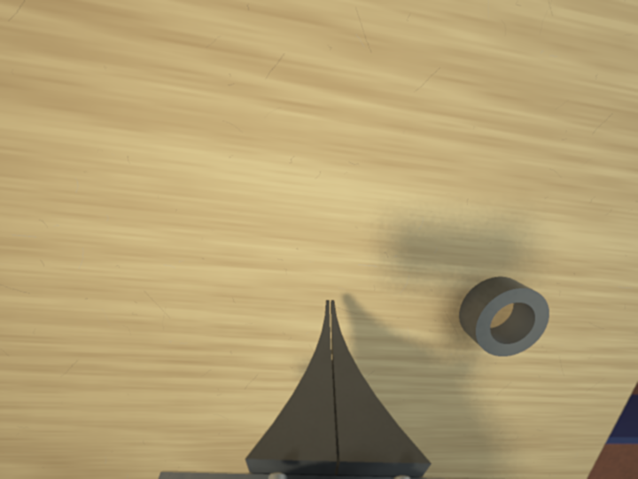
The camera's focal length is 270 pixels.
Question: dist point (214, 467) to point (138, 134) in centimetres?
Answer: 24.8

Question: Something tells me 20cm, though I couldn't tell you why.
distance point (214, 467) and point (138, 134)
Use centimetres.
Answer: 24.8

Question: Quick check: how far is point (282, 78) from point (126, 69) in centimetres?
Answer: 7.9

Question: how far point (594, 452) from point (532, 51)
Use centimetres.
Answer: 35.3

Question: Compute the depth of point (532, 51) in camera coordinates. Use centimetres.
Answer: 15.5

